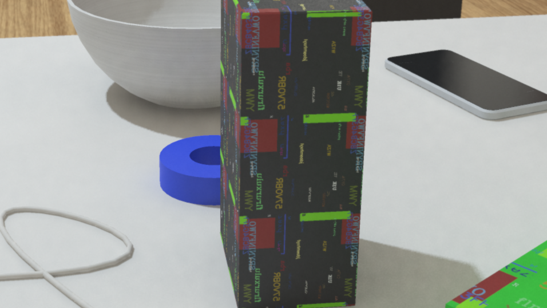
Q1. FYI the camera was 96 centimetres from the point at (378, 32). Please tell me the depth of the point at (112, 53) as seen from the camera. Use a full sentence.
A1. The distance from the camera to the point at (112, 53) is 72 centimetres.

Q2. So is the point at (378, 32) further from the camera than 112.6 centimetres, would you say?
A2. No

